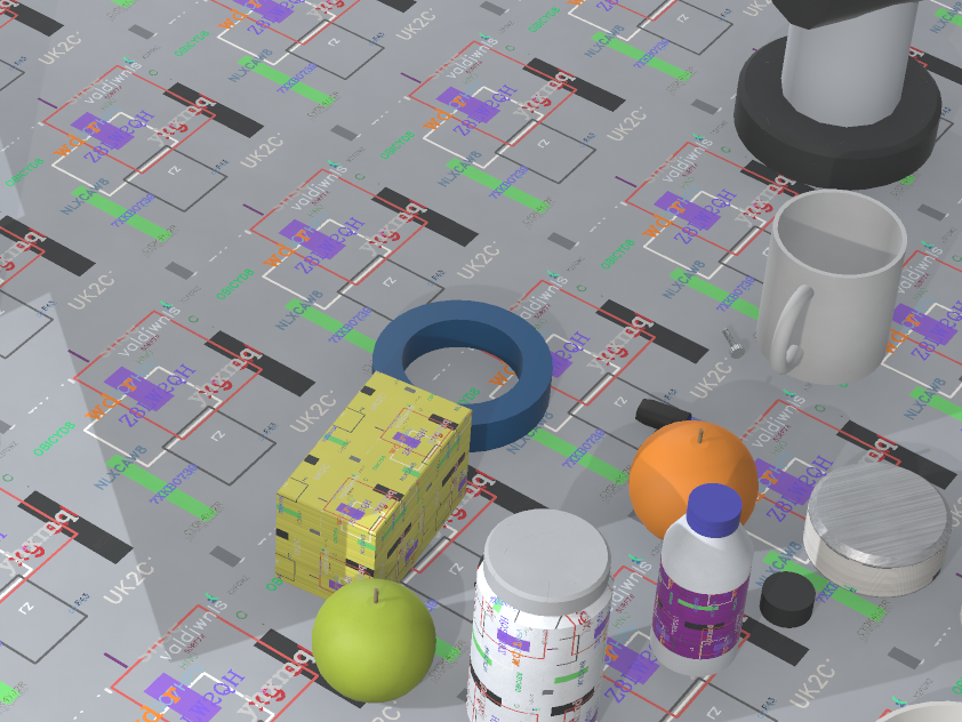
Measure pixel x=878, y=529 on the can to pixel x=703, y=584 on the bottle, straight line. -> 0.15 m
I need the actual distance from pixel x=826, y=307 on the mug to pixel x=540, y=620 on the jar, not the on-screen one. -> 0.37 m
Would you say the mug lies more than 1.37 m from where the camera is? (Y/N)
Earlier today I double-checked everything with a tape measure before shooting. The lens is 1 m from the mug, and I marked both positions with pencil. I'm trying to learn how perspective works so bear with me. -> N
